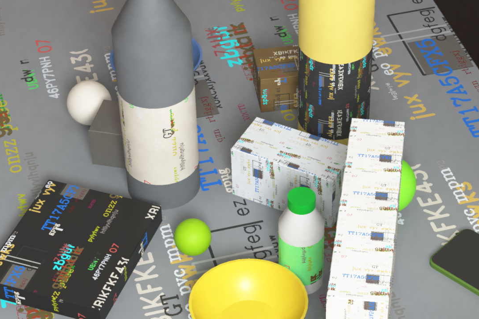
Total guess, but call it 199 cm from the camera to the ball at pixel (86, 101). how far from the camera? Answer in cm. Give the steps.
Actual size ≈ 5.5 cm
Opposite edges: (72, 117), (100, 83)
Size in pixels = √((100 - 72)² + (117 - 83)²) = 44 px
Focal length ≈ 1360 px
Depth = focal length · actual size / size in pixels = 1360 · 5.5 / 44 = 170.0 cm
